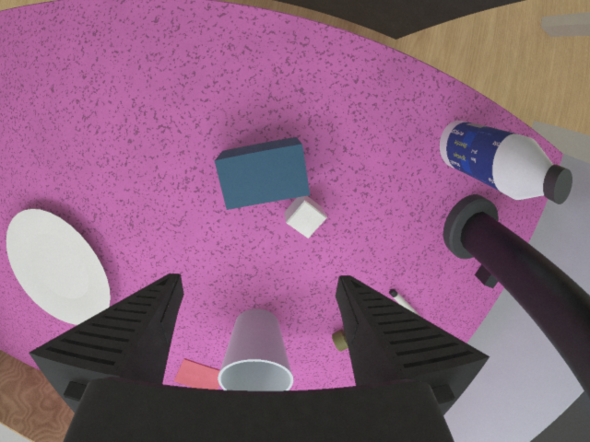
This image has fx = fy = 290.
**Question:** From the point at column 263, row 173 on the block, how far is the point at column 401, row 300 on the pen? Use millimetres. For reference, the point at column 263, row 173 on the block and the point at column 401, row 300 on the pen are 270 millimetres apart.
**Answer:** 270 millimetres

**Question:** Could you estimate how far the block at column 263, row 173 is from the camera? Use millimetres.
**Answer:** 251 millimetres

